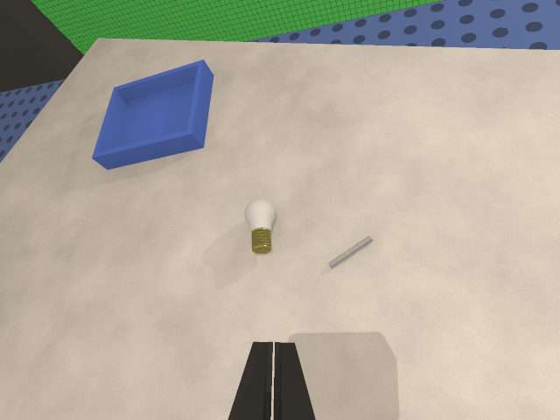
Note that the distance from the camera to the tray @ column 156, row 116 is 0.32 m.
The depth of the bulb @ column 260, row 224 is 0.216 m.
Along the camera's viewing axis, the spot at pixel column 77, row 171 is 0.327 m out.
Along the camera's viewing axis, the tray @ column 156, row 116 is 0.32 m out.
